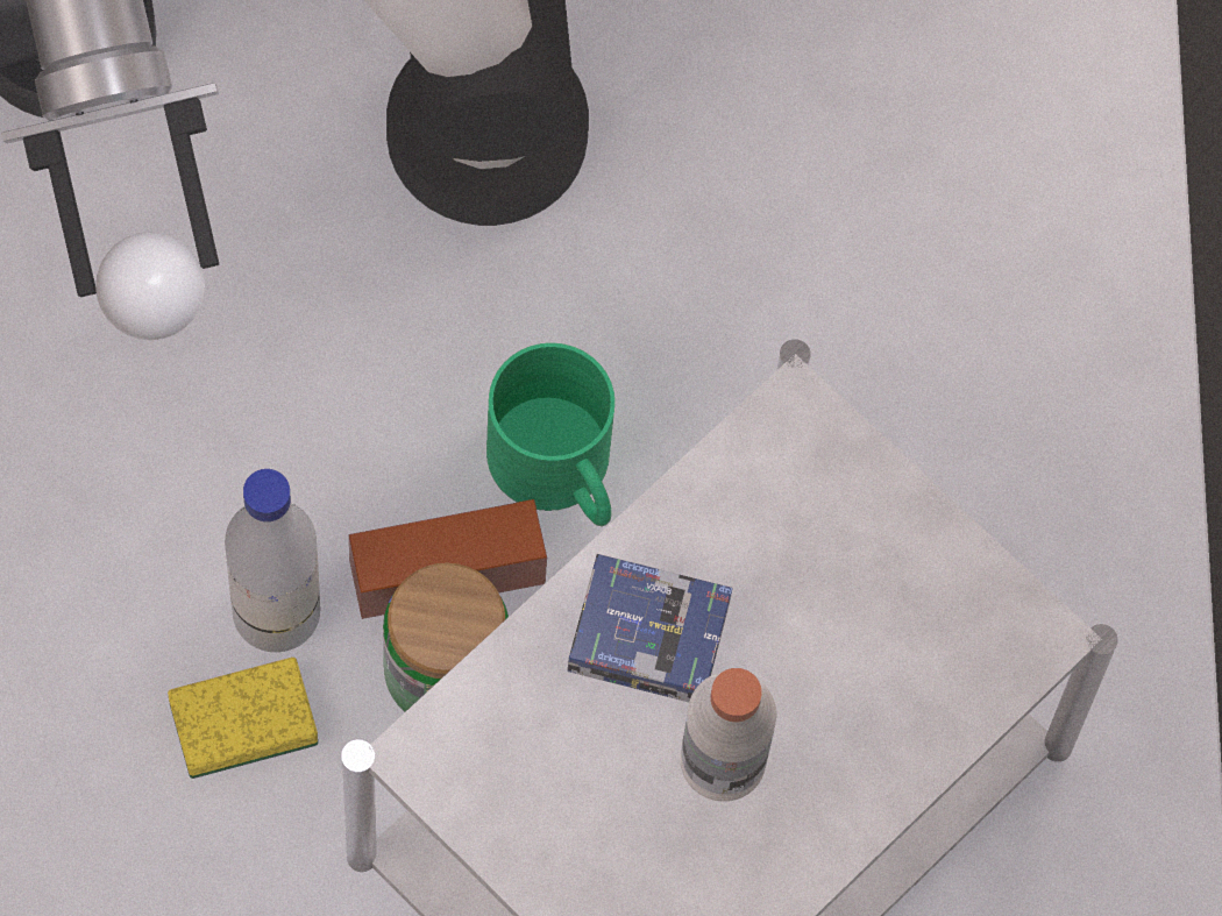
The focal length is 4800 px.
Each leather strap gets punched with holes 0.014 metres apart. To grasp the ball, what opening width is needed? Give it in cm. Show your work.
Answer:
Distance ≈ 293.4 cm
Edges: (111, 247), (188, 324)
Span in pixels = √((188 - 111)² + (324 - 247)²) = 109 px
True span = distance × span in pixels / focal length = 293.4 × 109 / 4800 = 6.7 cm
